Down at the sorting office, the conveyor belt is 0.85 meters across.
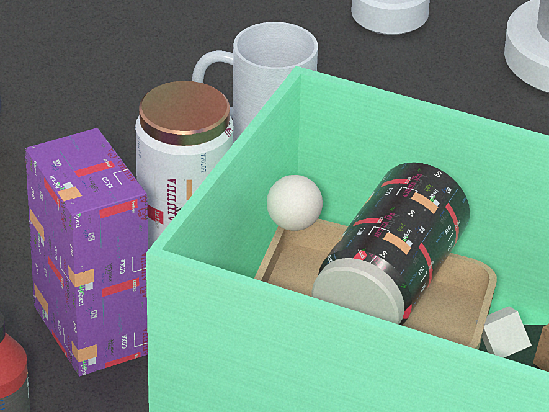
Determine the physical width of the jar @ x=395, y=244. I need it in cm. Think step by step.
Distance from the camera ≈ 165.8 cm
Endpoints: (353, 218), (437, 272)
Span in pixels = √((437 - 353)² + (272 - 218)²) = 100 px
Focal length ≈ 2240 px
Actual span = distance from the camera · span in pixels / focal length = 165.8 · 100 / 2240 = 7.4 cm
